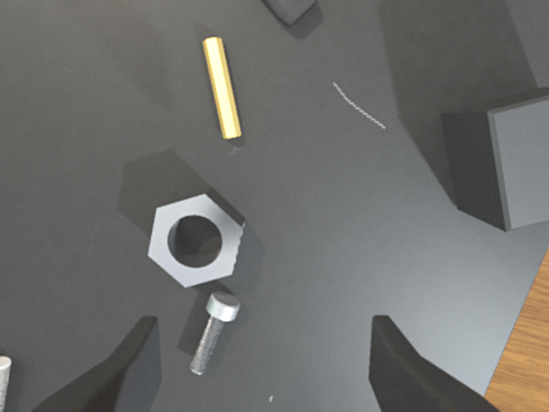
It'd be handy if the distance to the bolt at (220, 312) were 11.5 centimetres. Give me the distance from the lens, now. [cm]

Somewhere near 19.7 centimetres.

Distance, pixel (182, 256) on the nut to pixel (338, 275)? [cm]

It's about 7.8 centimetres.

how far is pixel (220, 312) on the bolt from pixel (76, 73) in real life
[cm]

That's roughly 13 centimetres.

